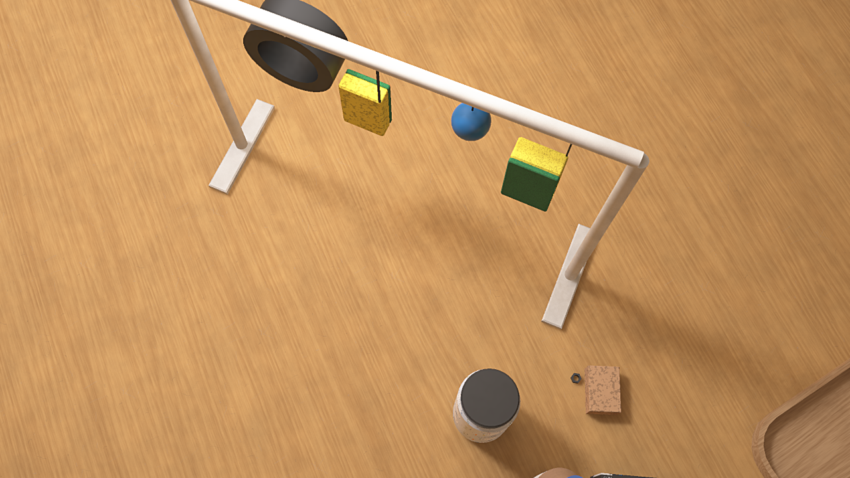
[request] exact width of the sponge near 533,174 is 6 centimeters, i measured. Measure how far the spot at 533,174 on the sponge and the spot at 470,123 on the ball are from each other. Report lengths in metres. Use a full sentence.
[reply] The Euclidean distance from the spot at 533,174 on the sponge to the spot at 470,123 on the ball measures 0.091 meters.
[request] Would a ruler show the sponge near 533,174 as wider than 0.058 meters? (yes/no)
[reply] yes
